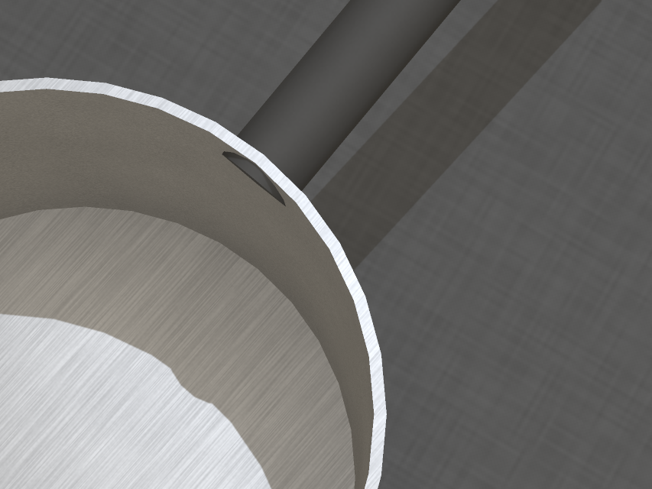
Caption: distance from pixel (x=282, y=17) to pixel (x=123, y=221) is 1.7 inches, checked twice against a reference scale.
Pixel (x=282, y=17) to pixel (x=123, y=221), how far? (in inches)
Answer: It comes to 1.7 inches.
